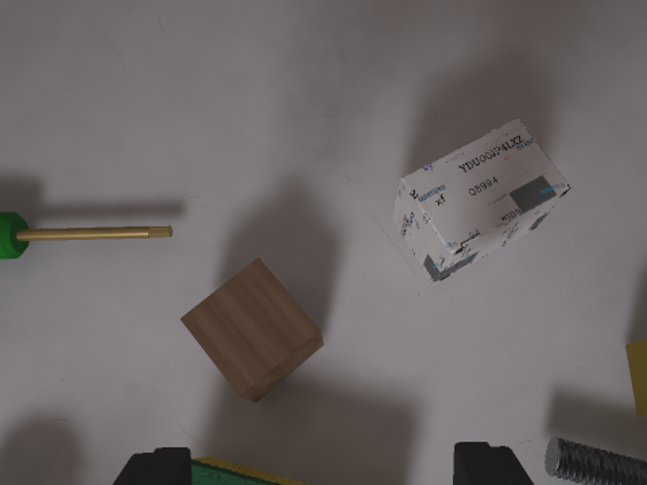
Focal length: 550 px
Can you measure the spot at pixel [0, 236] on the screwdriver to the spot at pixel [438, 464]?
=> 223 millimeters
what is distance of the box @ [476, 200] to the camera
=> 224 millimeters
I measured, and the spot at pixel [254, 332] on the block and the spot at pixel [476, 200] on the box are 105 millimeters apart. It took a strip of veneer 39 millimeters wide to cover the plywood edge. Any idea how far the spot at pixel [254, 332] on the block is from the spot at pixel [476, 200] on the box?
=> 105 millimeters
